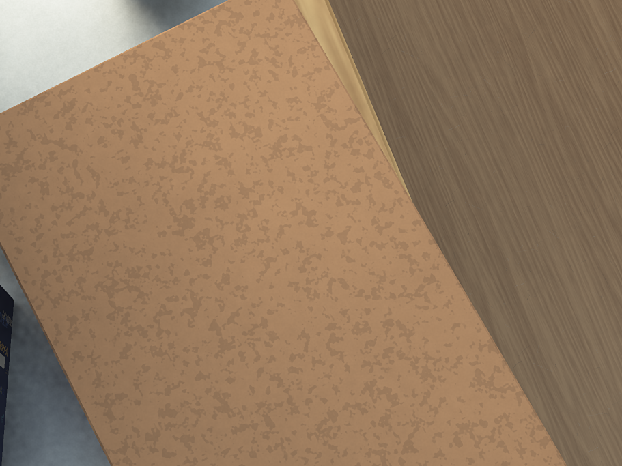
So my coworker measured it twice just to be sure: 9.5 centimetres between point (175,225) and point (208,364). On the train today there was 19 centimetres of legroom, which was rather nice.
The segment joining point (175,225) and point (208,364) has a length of 9.5 centimetres.
